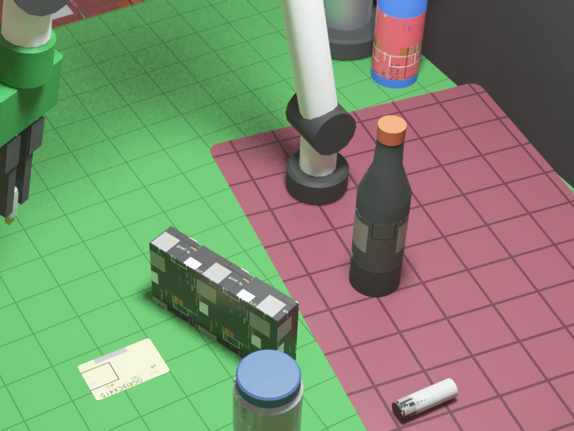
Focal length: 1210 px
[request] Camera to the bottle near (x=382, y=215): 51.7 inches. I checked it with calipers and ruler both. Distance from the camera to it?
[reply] 51.7 inches, as you mentioned.
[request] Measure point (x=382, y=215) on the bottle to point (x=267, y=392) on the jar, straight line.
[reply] I get 11.3 inches.
